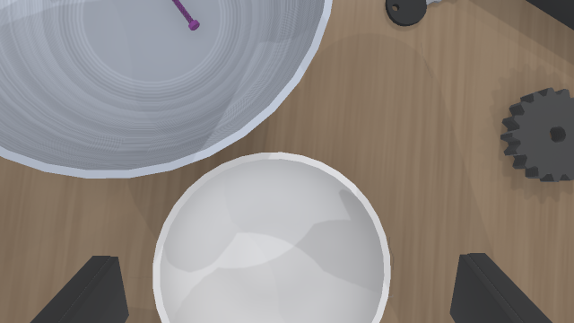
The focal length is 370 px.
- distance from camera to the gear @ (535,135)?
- Looks like 7.7 inches.
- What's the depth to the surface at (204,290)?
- 7 inches.
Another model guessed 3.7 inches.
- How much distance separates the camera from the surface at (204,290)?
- About 7 inches.
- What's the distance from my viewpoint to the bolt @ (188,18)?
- About 7.3 inches from the camera.
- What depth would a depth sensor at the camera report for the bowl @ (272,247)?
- 7.3 inches or so.
